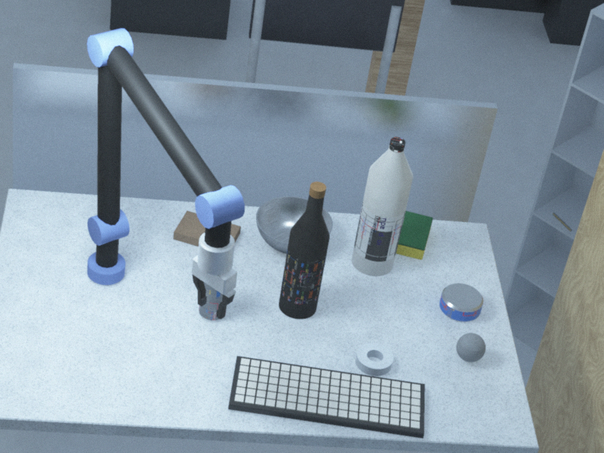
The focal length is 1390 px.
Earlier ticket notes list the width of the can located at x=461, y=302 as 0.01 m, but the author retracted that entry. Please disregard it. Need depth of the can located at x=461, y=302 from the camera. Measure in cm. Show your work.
Real size ~ 8.2 cm
Edges: (441, 296), (481, 308)
Apparent size = sqrt((481 - 441)**2 + (308 - 296)**2) = 42 px
Distance from the camera = focal length * real size / apparent size = 1390 * 8.2 / 42 = 271.4 cm
